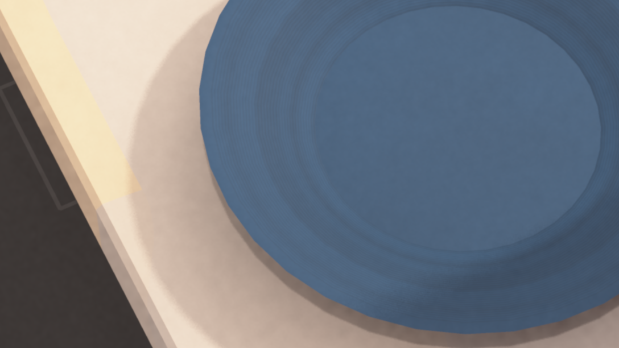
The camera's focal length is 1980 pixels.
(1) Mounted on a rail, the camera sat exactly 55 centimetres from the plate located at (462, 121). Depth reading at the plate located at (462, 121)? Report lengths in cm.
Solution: 55cm from the camera.
